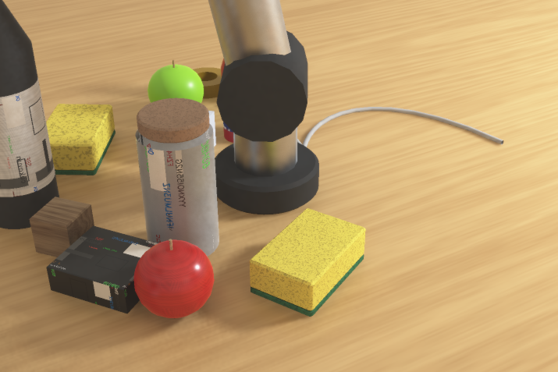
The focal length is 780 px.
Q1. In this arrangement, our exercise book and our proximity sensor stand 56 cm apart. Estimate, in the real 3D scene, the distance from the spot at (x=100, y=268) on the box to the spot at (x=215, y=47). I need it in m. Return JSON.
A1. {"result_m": 0.607}

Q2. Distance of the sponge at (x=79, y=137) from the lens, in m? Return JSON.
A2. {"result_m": 0.904}

